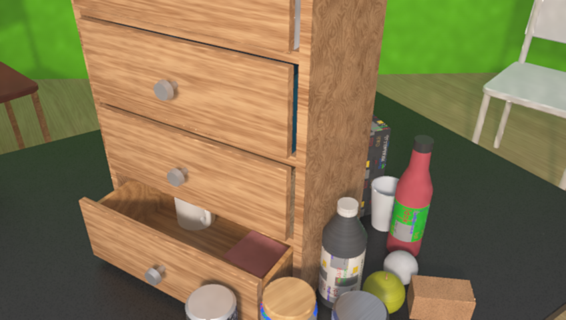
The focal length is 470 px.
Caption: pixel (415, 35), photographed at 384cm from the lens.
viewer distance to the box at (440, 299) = 88cm
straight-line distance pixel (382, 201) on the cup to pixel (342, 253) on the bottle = 26cm
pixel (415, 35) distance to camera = 384cm
